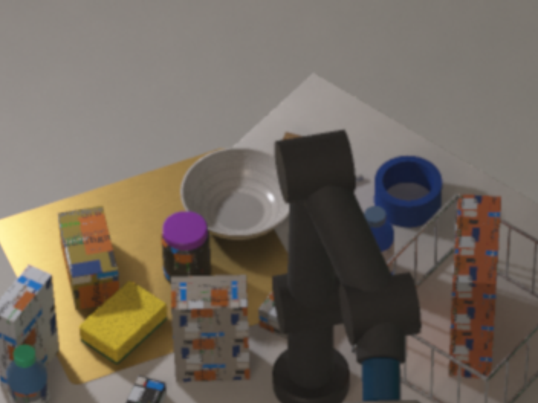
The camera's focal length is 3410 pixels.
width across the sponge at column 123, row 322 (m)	0.08
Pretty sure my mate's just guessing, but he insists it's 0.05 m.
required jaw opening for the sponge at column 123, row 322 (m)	0.08
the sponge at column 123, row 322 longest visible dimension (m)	0.12
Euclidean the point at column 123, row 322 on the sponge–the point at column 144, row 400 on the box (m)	0.14
